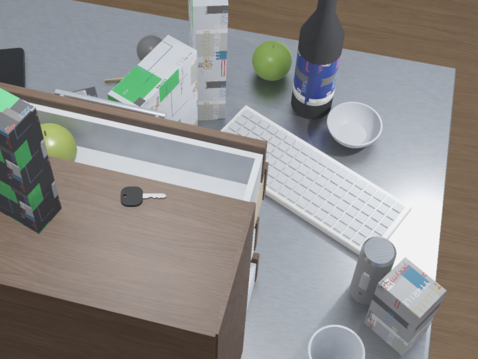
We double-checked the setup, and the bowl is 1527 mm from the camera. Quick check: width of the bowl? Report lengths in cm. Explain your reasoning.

Depth ≈ 152.7 cm (given)
Opposite edges: (336, 106), (372, 142)
Span in pixels = √((372 − 336)² + (142 − 106)²) = 51 px
Focal length ≈ 870 px
Actual span = depth × span in pixels ÷ focal length = 152.7 × 51 ÷ 870 = 9.0 cm
